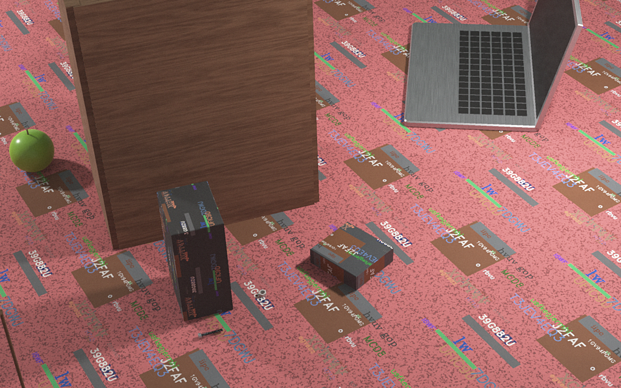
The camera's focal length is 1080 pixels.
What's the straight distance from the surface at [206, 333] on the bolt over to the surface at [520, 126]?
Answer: About 0.65 meters
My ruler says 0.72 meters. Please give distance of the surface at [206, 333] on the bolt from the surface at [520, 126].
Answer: 0.72 meters
